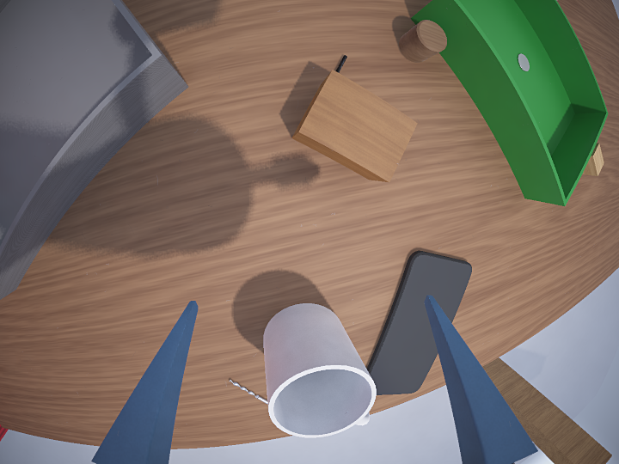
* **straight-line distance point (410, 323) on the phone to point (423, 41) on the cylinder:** 0.237 m
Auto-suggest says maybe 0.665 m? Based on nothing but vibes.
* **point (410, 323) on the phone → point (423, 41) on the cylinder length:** 0.237 m
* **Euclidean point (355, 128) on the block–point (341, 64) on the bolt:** 0.065 m
